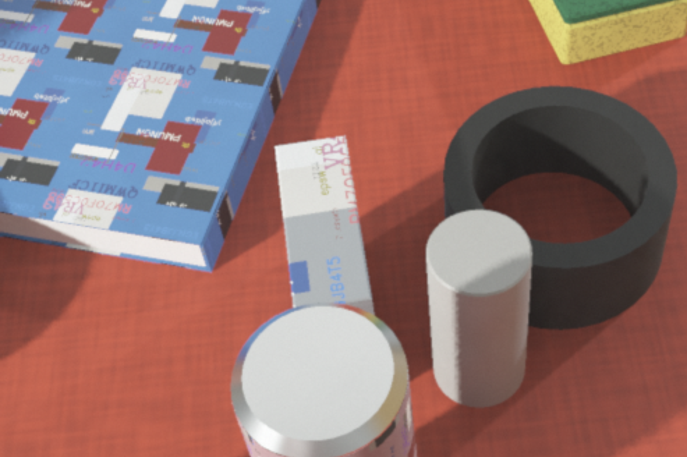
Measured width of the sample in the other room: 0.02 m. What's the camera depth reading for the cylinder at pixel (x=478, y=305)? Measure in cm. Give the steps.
Physical span ≈ 3.7 cm
Edges: (429, 308), (527, 308)
Span in pixels = 527 - 429 = 98 px
Focal length ≈ 1160 px
Distance = focal length · physical span / span in pixels = 1160 · 3.7 / 98 = 43.8 cm
